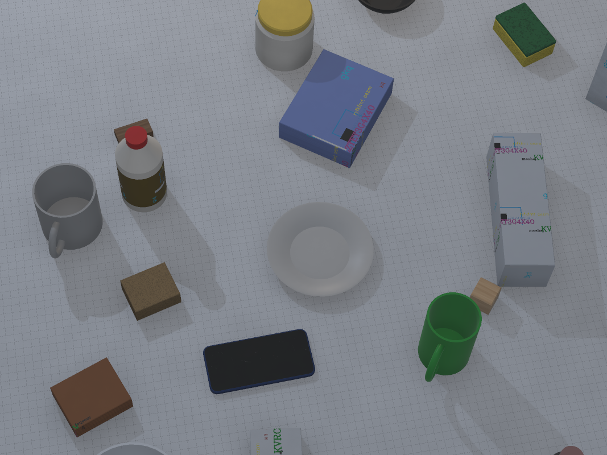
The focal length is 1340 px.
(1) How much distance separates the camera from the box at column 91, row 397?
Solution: 1.77 m
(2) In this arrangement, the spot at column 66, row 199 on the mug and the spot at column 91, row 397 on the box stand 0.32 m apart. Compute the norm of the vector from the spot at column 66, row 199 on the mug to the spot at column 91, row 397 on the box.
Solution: 0.32 m
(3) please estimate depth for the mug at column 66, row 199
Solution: 1.93 m
